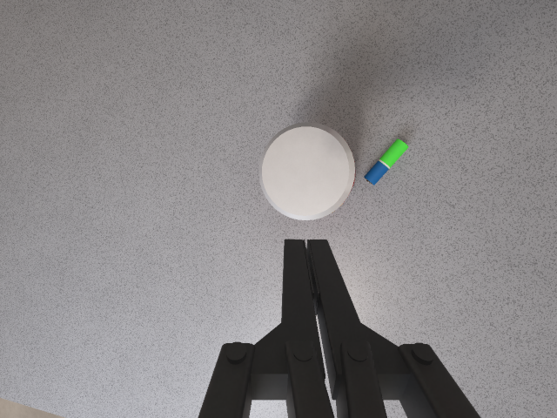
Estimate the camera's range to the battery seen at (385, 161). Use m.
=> 0.271
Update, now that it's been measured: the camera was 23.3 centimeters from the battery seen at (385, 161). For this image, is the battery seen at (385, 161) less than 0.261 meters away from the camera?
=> yes
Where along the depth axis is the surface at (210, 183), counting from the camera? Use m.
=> 0.297
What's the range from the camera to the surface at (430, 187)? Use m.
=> 0.236
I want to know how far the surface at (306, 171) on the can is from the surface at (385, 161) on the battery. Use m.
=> 0.1
